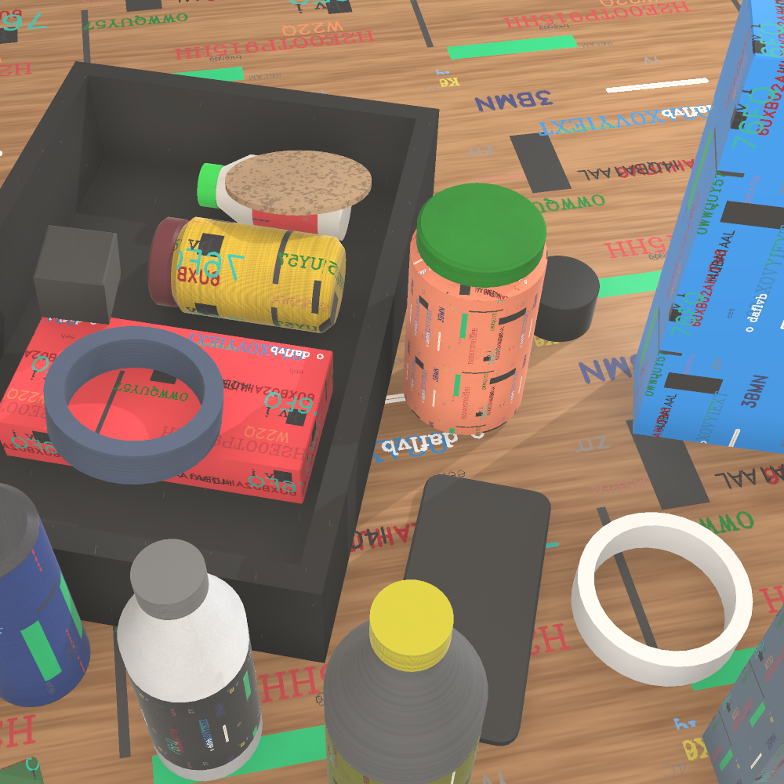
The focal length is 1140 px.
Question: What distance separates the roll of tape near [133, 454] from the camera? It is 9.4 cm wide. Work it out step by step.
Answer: True size ≈ 9.4 cm (your figure)
Endpoints: (45, 405), (223, 405)
Size in pixels = 223 − 45 = 178 px
Depth = focal length × true size ÷ size in pixels = 1140 × 9.4 ÷ 178 = 60.2 cm
